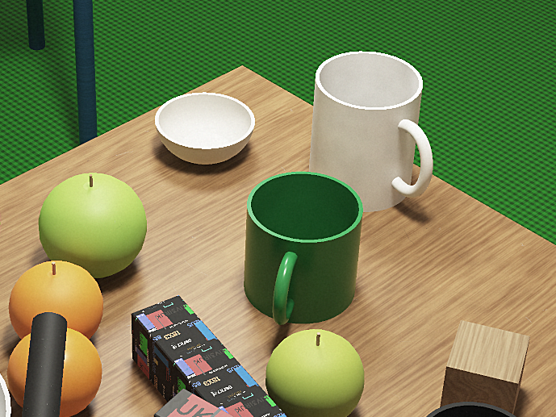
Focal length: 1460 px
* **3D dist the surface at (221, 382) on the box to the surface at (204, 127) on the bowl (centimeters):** 35.8
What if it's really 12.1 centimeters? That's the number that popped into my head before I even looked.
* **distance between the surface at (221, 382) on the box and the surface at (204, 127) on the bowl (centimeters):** 35.8
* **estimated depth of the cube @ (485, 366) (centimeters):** 99.4
